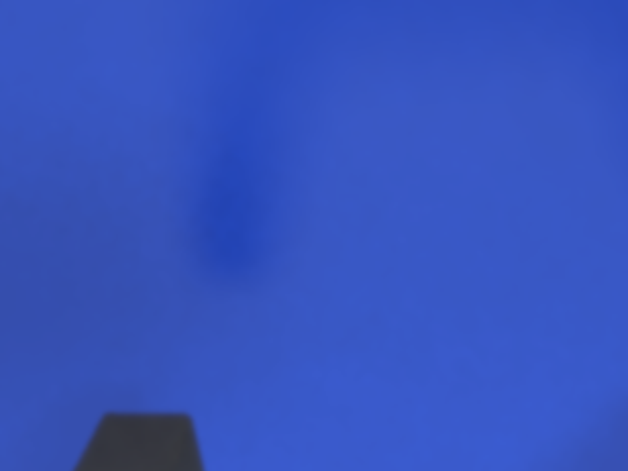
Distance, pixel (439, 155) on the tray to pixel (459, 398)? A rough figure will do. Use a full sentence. As the crow flies, pixel (439, 155) on the tray to pixel (459, 398) is 4 cm.
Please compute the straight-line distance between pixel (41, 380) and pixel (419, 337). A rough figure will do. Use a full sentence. In the real scene, pixel (41, 380) and pixel (419, 337) are separated by 5 cm, point to point.
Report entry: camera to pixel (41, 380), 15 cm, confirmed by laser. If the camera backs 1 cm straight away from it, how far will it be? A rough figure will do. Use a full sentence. That comes to 16 cm.
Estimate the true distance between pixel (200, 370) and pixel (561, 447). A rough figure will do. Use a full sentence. The direct distance between pixel (200, 370) and pixel (561, 447) works out to 5 cm.
